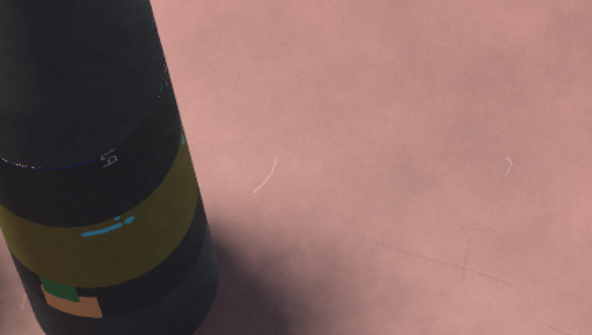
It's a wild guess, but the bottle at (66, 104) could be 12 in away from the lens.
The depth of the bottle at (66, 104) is 36.7 in.
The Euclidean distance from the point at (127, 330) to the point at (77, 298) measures 1.2 in.
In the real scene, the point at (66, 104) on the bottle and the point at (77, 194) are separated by 2.2 in, point to point.
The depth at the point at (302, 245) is 43.8 in.
